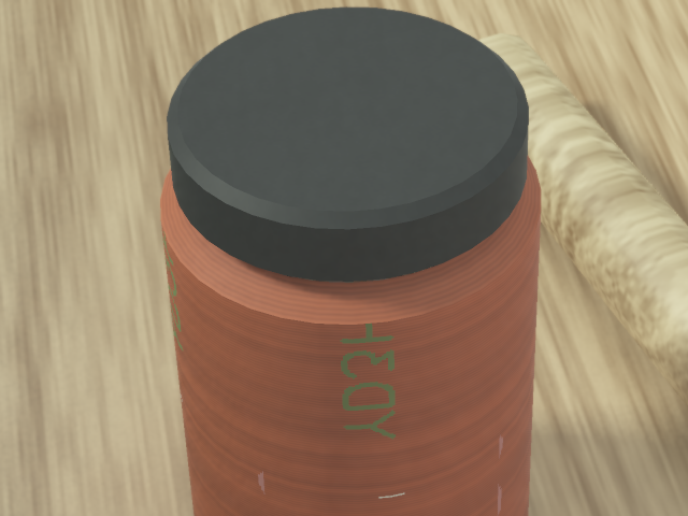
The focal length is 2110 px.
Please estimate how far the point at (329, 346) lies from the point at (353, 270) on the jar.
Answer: 1.5 cm
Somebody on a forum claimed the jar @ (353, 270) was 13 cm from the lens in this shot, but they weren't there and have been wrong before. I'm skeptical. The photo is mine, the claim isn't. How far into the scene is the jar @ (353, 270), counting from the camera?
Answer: 33.8 cm
